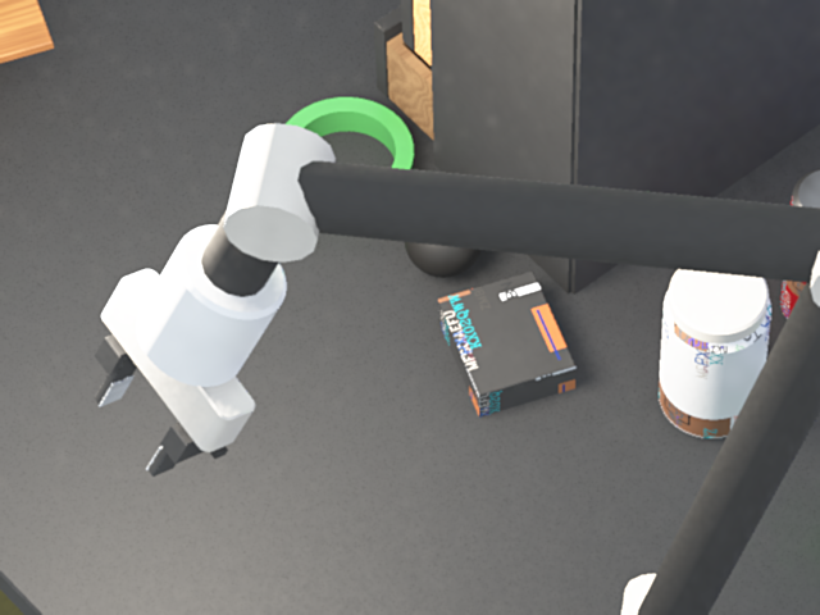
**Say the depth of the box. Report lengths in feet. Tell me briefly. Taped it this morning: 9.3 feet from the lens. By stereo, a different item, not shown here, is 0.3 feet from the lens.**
It's 9.3 feet, as stated.

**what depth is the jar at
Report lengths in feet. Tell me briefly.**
The depth is 8.9 feet.

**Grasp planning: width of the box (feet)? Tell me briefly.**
0.3 feet wide.

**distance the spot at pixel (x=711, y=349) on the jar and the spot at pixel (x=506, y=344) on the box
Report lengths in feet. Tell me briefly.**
Straight line: 0.6 feet.

